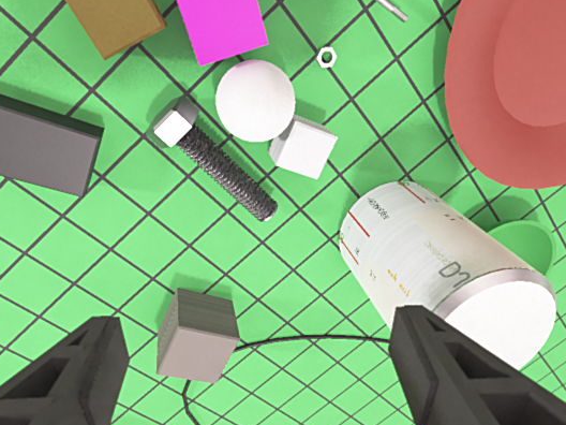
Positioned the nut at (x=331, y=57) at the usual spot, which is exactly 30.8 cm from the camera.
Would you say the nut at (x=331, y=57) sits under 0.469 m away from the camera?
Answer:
yes
